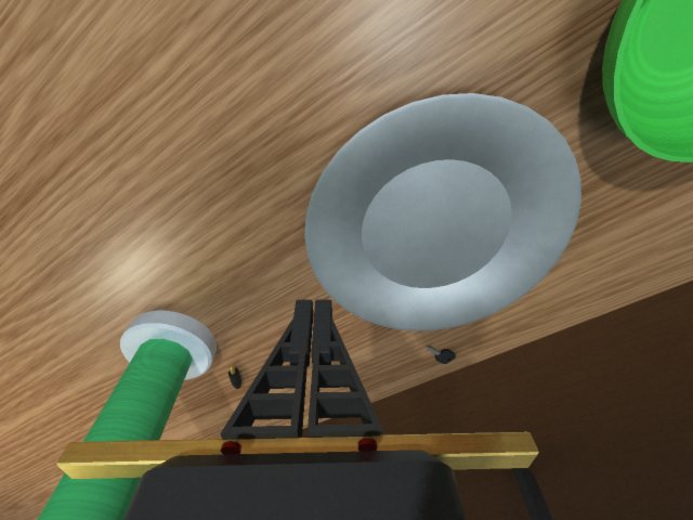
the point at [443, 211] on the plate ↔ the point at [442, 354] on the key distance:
18.2 cm
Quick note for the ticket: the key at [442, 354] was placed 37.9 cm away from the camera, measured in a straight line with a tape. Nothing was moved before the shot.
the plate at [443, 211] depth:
27.3 cm
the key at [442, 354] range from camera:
37.9 cm
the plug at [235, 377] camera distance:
38.6 cm
